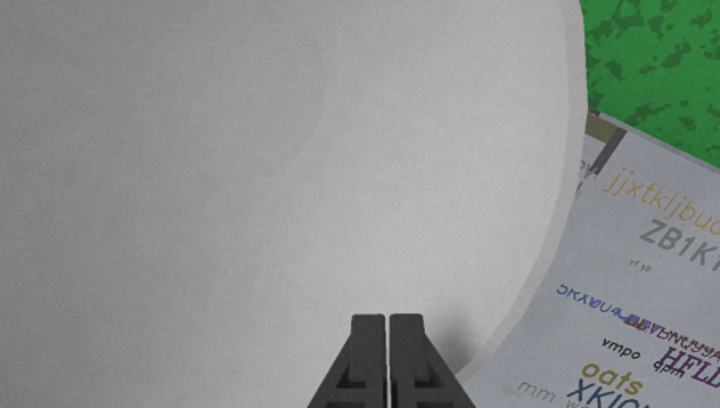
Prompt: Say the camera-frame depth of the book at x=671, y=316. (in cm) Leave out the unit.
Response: 16.9

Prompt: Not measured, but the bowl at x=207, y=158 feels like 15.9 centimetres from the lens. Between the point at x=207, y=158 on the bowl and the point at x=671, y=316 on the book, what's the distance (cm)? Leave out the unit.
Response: 15.1

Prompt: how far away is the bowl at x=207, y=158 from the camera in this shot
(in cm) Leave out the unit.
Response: 16.7

